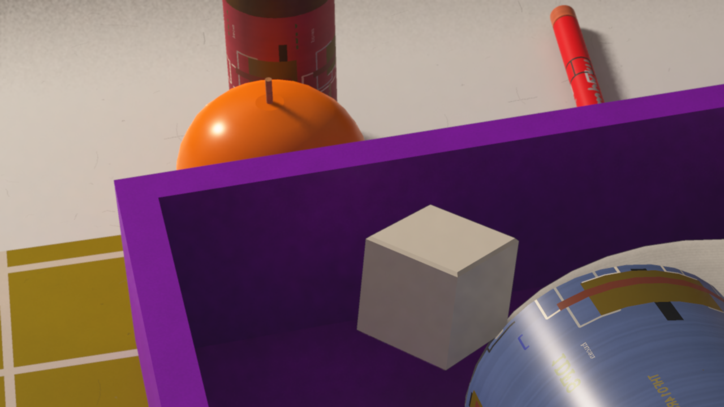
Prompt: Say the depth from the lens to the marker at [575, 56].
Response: 73.5 centimetres.

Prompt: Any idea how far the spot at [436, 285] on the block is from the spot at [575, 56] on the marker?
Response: 25.5 centimetres.

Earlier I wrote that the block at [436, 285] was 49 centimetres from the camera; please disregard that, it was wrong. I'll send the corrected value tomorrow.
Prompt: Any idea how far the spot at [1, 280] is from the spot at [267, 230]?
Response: 12.4 centimetres.

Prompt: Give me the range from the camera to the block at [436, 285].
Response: 50.7 centimetres.

